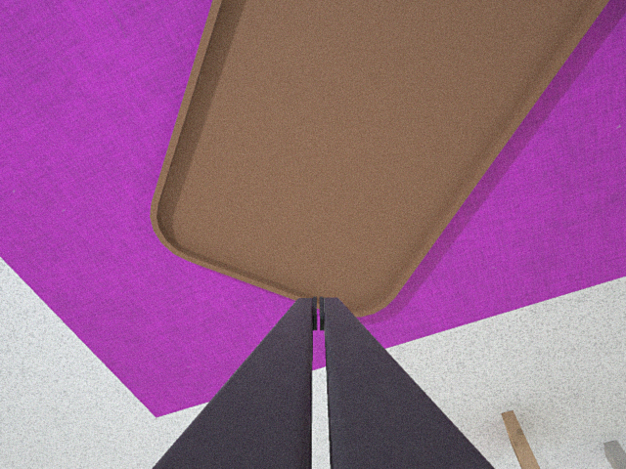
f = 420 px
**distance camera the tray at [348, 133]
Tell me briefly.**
It's roughly 28.3cm from the lens.

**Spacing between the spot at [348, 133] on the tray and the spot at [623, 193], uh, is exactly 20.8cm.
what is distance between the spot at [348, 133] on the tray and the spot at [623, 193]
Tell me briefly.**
From what you told me, 20.8cm.

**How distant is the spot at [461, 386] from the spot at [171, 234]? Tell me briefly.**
It comes to 167.5cm.

